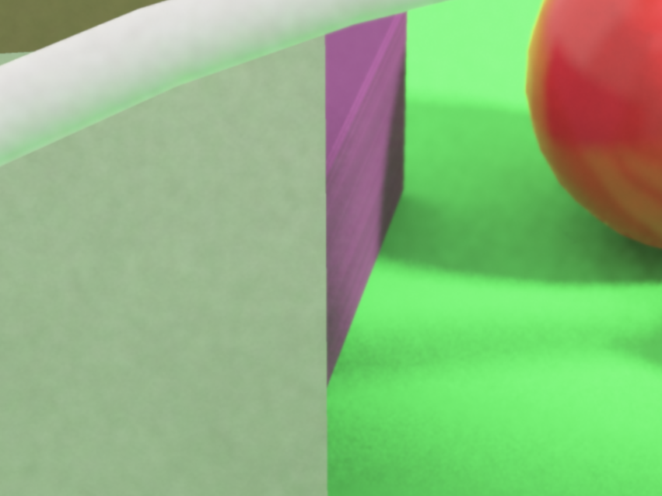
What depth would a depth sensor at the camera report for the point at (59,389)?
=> 10 in
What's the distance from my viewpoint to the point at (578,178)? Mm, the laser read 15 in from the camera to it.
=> 15 in
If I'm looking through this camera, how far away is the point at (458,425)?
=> 13.7 in
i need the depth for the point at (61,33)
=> 9 in
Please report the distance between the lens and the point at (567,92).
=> 14.7 in
